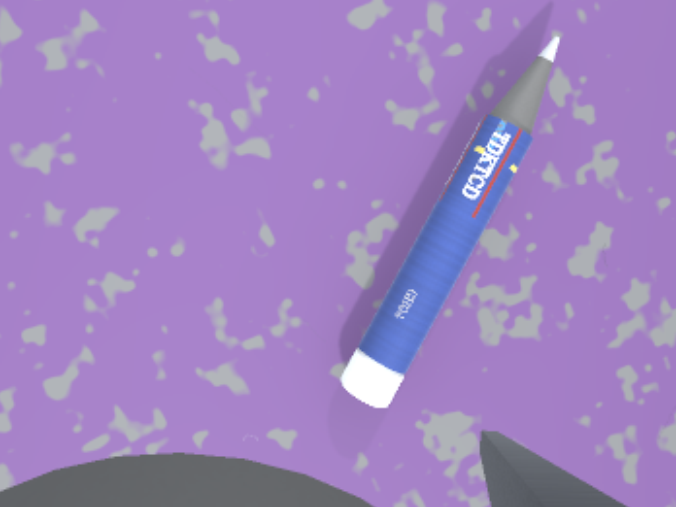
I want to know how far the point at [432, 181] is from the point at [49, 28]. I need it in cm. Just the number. 10.7
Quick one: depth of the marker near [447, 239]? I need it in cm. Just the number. 20.7
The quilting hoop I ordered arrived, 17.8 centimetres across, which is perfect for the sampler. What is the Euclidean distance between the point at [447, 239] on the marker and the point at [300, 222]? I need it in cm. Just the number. 3.9
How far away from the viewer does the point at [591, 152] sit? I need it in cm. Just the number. 22.4
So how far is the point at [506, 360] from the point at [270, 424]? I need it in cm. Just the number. 6.8
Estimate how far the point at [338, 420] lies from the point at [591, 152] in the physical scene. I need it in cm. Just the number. 10.2
